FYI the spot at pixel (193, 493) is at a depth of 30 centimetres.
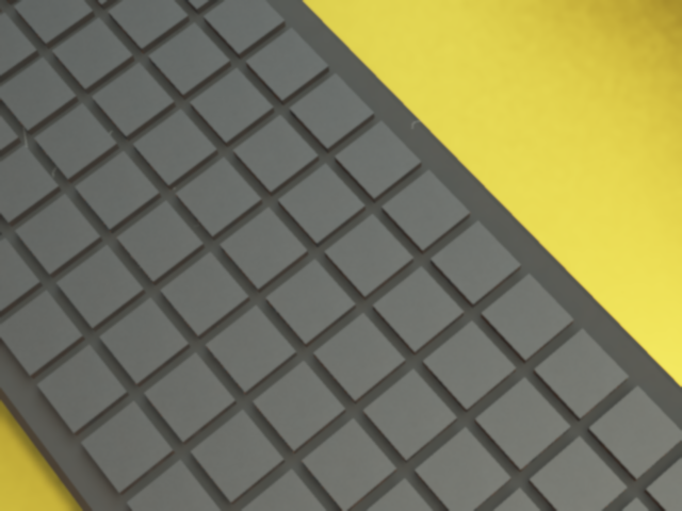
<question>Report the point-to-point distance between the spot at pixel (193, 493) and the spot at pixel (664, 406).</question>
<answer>11 centimetres.</answer>
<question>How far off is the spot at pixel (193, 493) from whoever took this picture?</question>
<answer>30 centimetres.</answer>
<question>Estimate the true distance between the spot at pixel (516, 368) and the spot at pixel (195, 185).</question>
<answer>9 centimetres.</answer>
